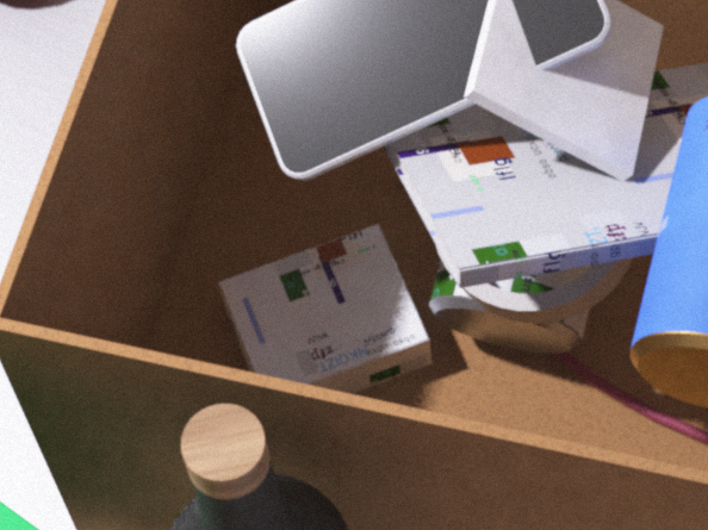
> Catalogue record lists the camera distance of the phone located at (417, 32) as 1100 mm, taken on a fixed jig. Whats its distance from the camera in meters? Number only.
1.1
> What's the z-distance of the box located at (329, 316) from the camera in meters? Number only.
1.211
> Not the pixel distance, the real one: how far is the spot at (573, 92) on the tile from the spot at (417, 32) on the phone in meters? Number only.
0.073
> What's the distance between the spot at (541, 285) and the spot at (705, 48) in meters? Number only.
0.16
